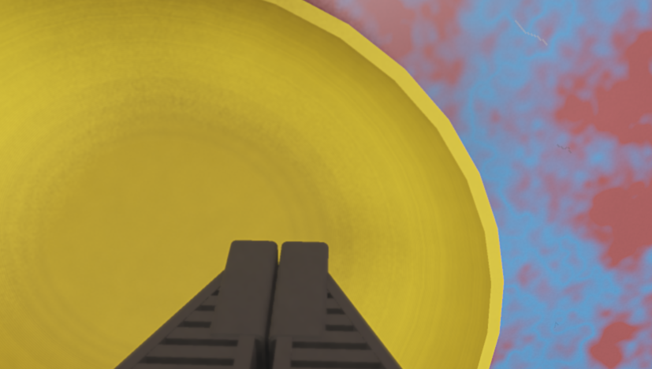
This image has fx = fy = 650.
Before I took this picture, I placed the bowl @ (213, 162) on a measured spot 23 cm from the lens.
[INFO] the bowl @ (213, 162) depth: 23 cm
